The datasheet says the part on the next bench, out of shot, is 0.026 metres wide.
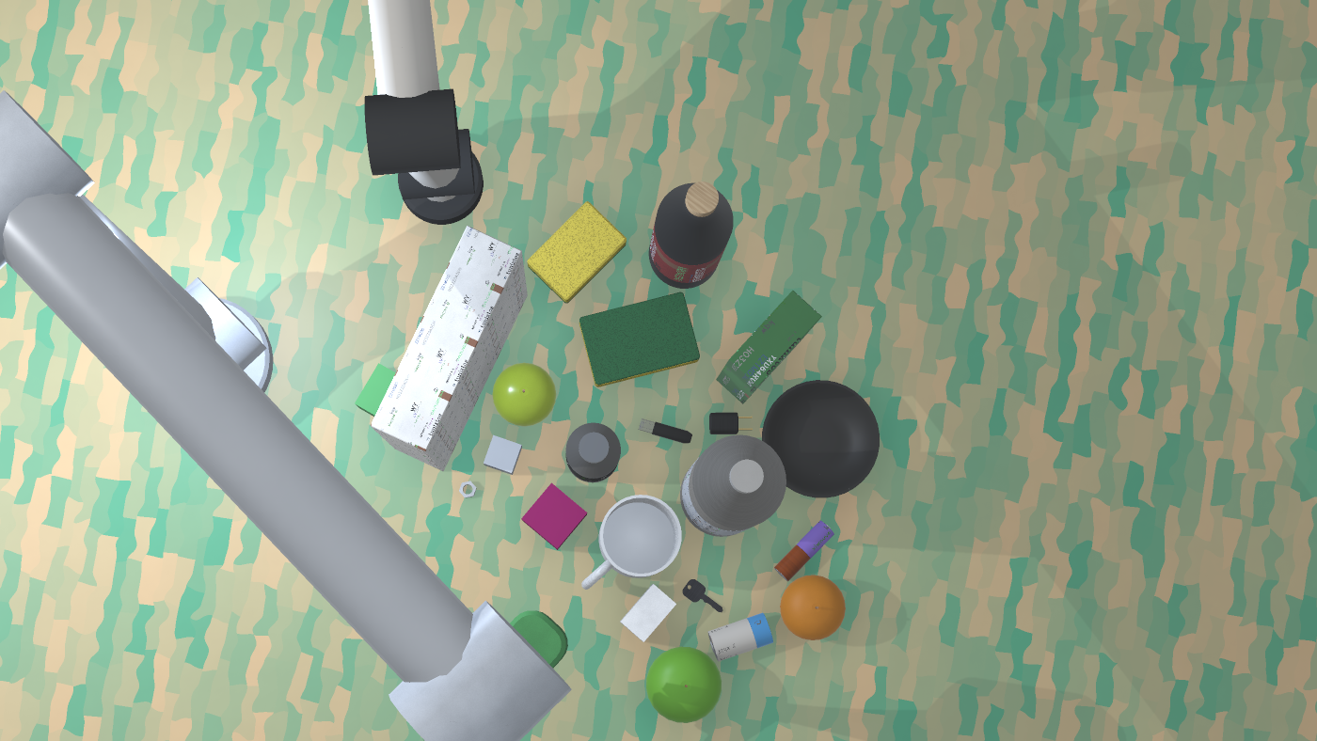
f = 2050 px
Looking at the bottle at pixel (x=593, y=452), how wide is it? 0.05 metres
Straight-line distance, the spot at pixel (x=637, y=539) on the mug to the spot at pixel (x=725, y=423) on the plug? 0.15 metres
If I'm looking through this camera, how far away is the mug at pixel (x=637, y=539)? 2.15 metres
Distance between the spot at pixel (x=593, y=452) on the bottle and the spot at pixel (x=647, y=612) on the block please 0.19 metres
